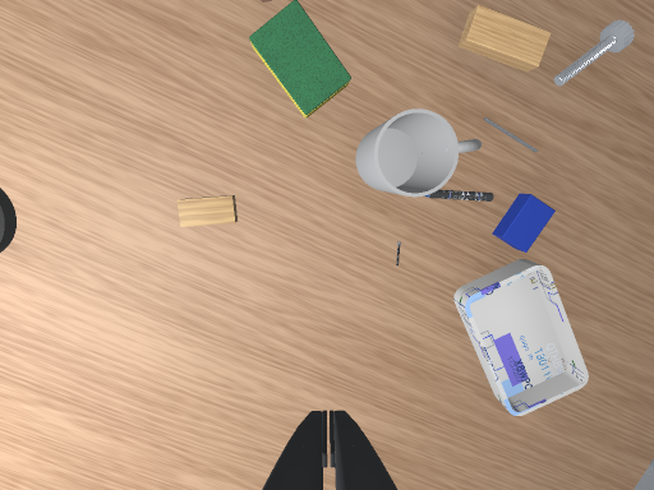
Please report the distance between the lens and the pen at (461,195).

428 mm.

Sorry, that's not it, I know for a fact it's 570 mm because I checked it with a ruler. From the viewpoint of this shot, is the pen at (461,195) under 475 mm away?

Nope.

